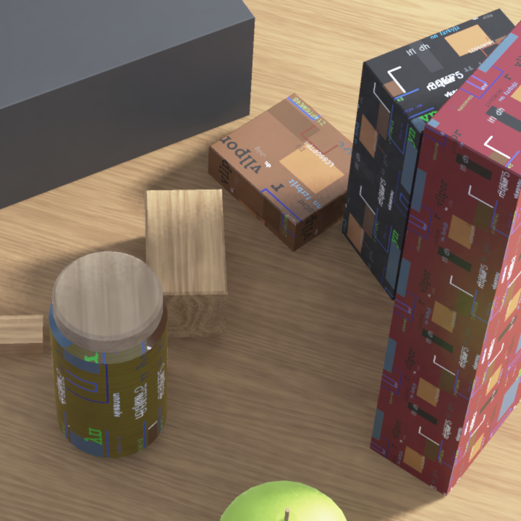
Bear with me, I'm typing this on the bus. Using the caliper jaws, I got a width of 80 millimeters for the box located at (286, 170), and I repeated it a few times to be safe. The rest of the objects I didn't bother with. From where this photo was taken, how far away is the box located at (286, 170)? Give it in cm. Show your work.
Actual size ≈ 8.0 cm (from the question)
Edge pixels: (244, 124), (343, 215)
Size in pixels = √((343 - 244)² + (215 - 124)²) = 134 px
Focal length ≈ 1850 px
Depth = focal length · actual size / size in pixels = 1850 · 8.0 / 134 = 110.4 cm
